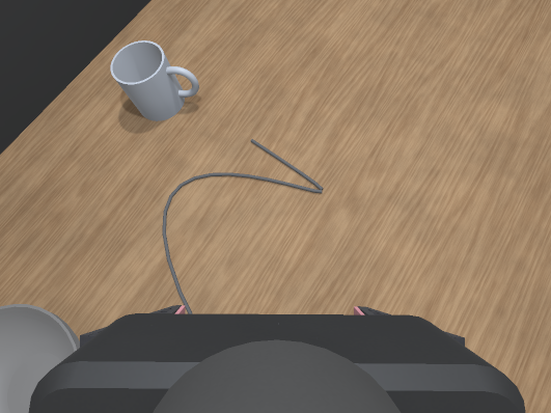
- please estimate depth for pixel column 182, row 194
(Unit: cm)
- approximately 41.7 cm
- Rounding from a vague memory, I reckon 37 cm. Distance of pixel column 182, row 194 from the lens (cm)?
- approximately 41.7 cm
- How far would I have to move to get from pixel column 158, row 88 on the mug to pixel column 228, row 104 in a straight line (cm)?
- approximately 10.4 cm
